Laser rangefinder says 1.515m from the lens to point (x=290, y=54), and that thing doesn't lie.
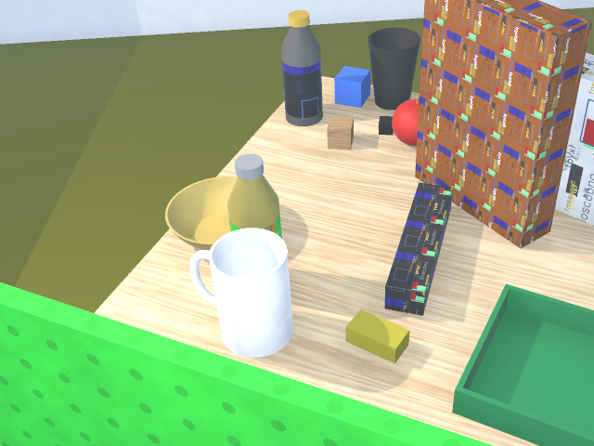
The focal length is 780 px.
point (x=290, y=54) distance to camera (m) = 1.515
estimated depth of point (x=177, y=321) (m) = 1.194
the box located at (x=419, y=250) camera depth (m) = 1.218
